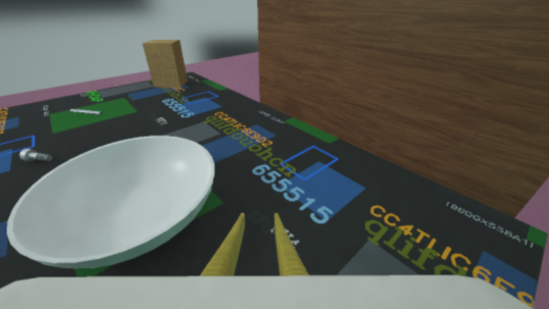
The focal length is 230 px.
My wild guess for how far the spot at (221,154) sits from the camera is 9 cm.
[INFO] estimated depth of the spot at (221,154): 31 cm.
